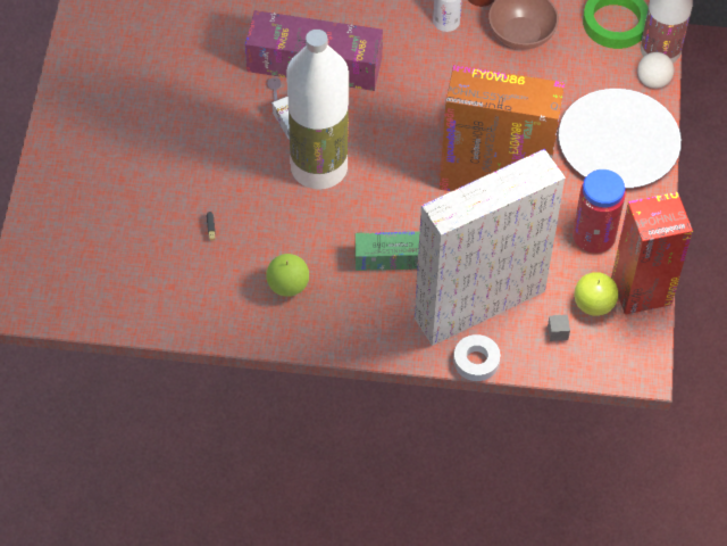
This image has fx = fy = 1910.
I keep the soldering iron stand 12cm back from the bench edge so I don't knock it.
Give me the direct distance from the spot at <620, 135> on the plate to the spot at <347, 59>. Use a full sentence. As the crow flies, the spot at <620, 135> on the plate to the spot at <347, 59> is 44cm.
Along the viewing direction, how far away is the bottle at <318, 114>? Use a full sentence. The range from the camera to the bottle at <318, 114> is 276cm.
